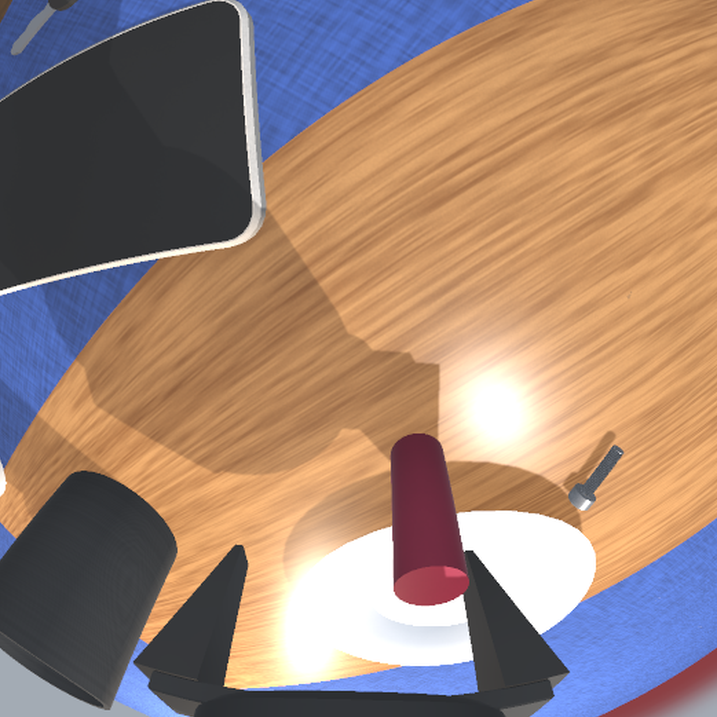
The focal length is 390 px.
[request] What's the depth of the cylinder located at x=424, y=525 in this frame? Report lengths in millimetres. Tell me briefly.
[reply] It's 94 mm away.
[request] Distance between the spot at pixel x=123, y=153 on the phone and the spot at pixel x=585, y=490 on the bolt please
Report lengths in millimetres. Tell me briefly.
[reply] Estimated: 202 mm.
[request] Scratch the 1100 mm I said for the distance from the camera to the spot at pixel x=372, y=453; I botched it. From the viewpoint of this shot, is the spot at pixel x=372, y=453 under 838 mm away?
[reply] yes
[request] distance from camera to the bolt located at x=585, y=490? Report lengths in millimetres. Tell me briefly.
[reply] 133 mm.
